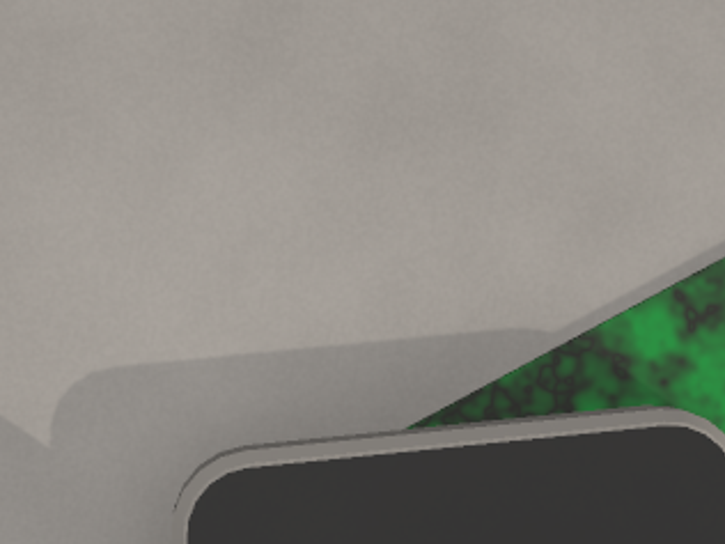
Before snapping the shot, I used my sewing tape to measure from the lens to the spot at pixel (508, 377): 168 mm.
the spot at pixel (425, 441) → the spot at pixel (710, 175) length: 55 mm
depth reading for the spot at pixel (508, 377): 168 mm
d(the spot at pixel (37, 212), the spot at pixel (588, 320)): 77 mm
